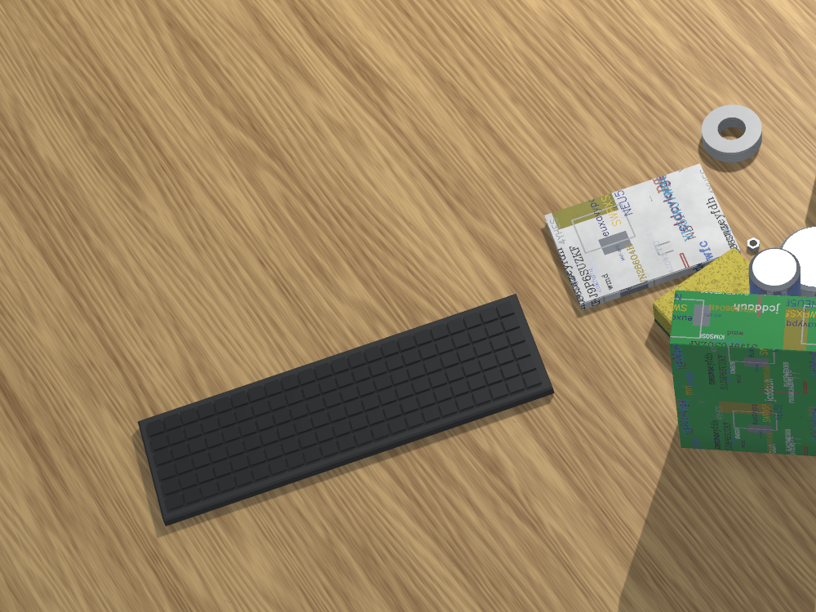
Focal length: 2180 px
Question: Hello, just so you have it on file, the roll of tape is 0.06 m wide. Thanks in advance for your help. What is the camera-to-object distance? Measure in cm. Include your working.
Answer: True span = 6.0 cm (your figure)
Opposite edges: (702, 133), (761, 133)
Span in pixels = 761 − 702 = 59 px
Distance = focal length × true span ÷ span in pixels = 2180 × 6.0 ÷ 59 = 221.7 cm
